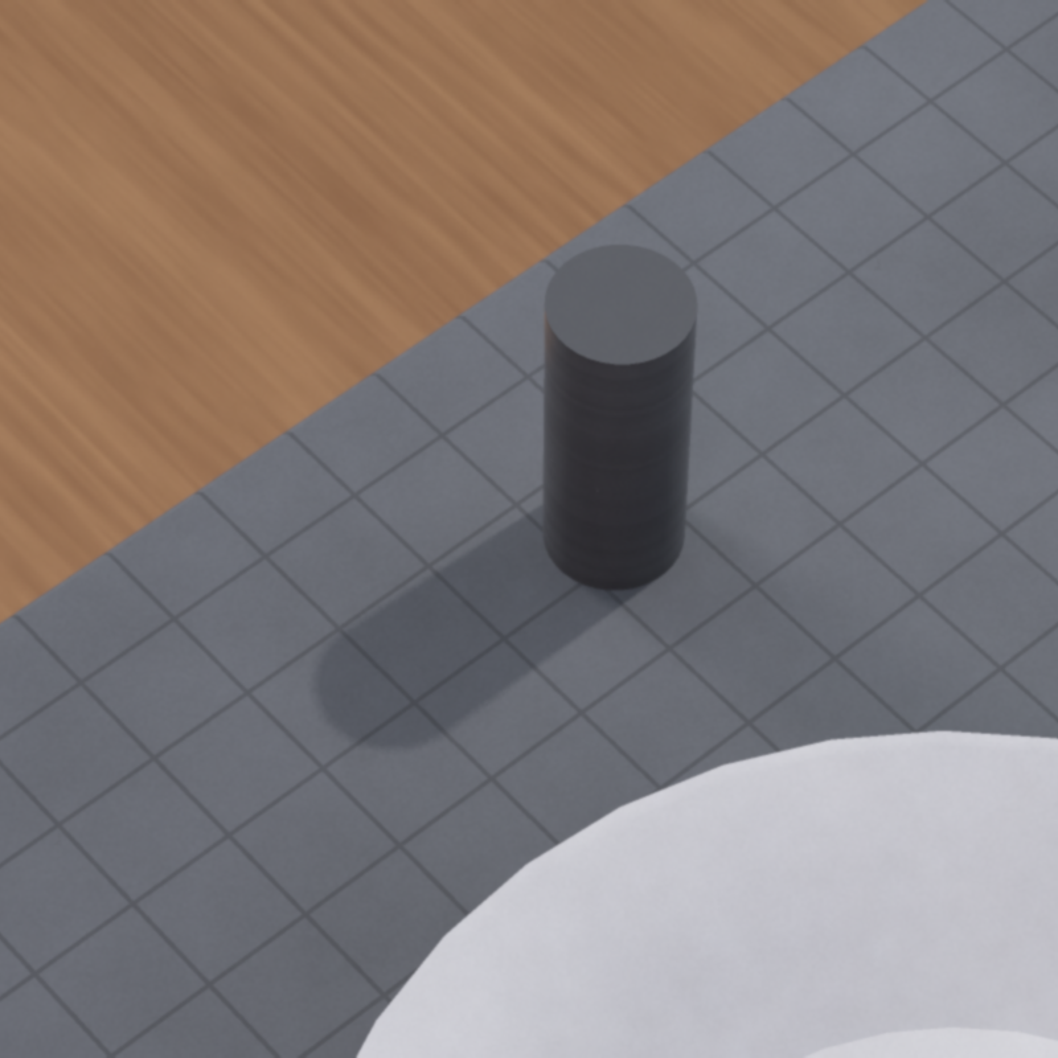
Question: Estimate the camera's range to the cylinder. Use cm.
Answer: Roughly 69.2 cm.

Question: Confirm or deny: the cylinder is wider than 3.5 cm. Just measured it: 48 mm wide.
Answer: Yes.

